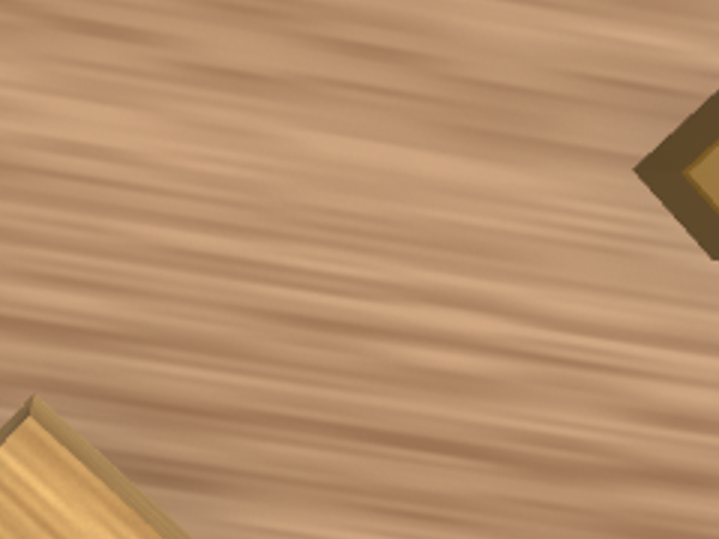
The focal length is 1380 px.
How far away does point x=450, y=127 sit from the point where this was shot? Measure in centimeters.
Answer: around 26 centimetres
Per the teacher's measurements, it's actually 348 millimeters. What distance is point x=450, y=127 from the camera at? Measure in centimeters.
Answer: 34.8 centimetres
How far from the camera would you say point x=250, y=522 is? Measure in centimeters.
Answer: around 34.8 centimetres
